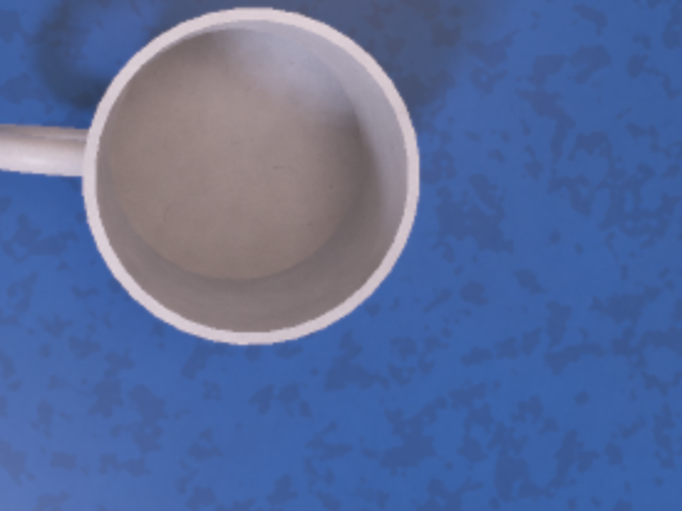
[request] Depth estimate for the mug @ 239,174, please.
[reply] Roughly 408 mm from the viewpoint.
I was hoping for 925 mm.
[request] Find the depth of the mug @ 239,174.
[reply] It's roughly 408 mm from the lens.
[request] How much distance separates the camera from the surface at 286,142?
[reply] Estimated at 408 mm.
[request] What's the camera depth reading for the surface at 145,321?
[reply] 415 mm.
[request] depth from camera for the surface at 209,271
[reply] Its depth is about 411 mm.
